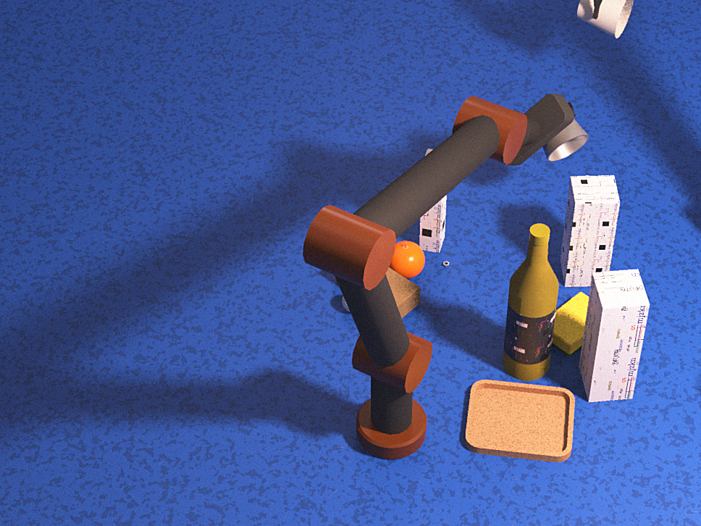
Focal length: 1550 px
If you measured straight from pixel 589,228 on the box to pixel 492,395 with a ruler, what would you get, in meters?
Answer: approximately 0.32 meters
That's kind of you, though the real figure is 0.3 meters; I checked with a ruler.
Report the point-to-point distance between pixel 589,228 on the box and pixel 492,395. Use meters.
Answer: 0.3 meters
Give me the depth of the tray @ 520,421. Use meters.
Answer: approximately 2.25 meters
